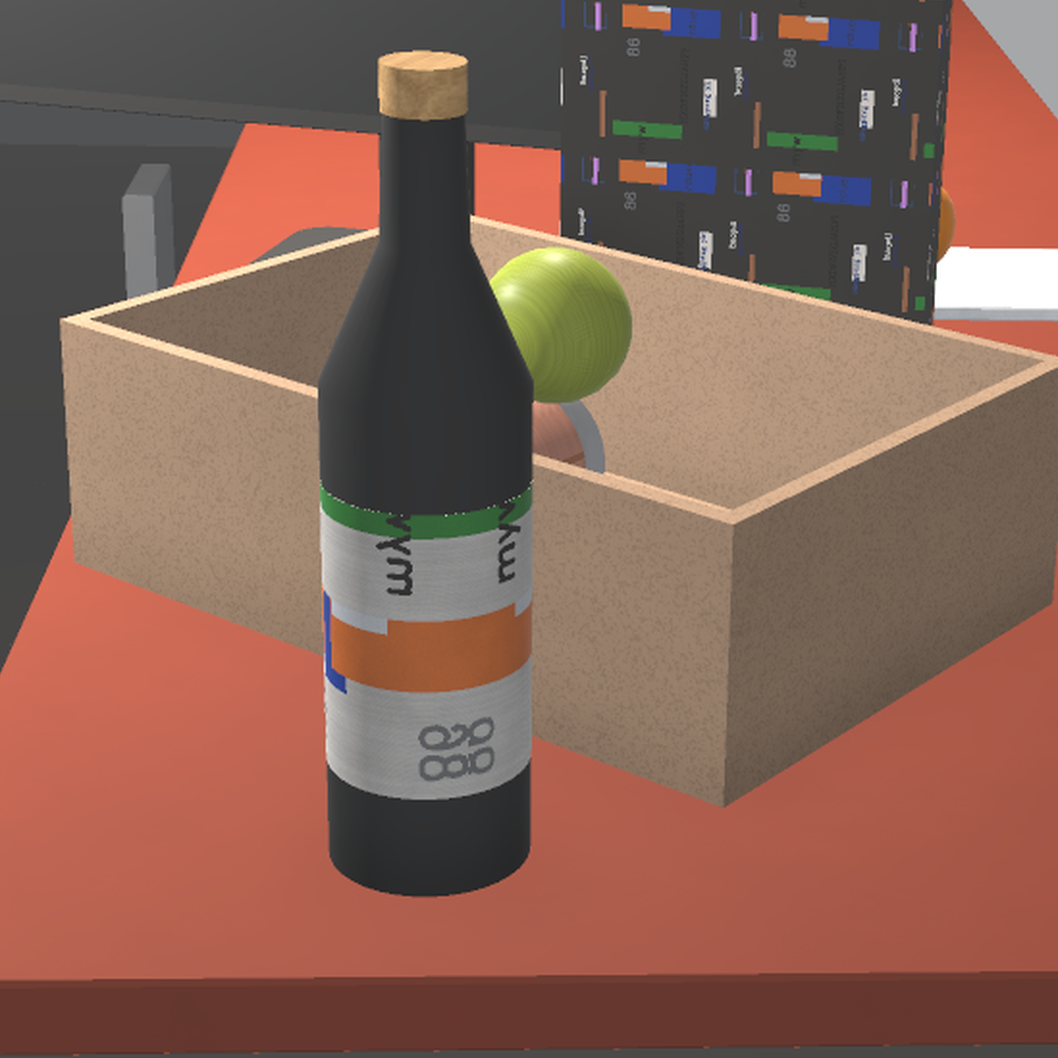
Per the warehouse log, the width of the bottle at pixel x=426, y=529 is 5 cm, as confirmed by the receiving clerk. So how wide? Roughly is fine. 5 cm.
